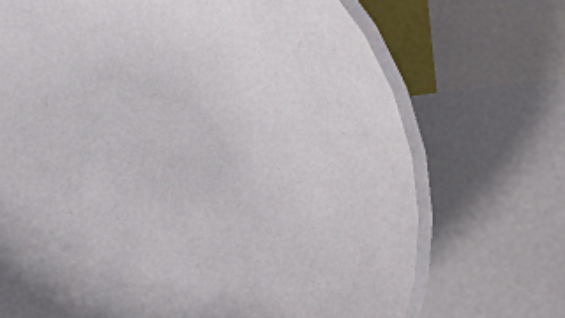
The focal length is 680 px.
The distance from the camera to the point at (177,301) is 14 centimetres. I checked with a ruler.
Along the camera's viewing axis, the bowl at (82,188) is 13.9 centimetres out.
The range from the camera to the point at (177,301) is 14 centimetres.
